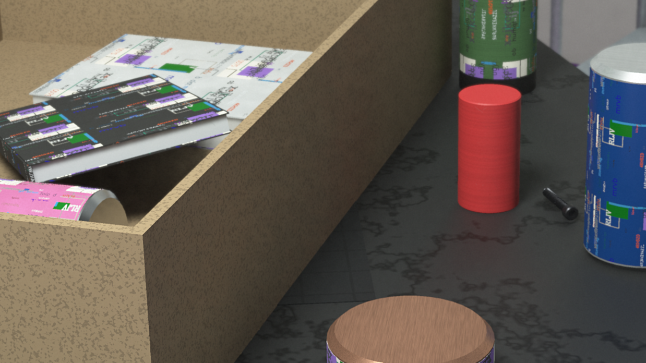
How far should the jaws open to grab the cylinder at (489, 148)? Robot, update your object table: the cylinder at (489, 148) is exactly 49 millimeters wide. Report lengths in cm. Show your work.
Real size = 4.9 cm (from the question)
So the width is 4.9 cm.
